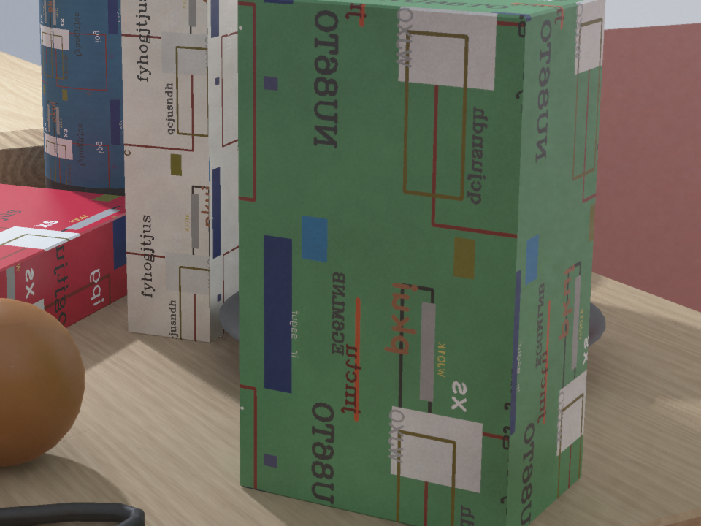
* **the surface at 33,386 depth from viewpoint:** 55.4 cm
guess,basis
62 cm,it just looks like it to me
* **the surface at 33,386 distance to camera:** 55.4 cm
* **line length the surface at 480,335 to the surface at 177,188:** 22.8 cm
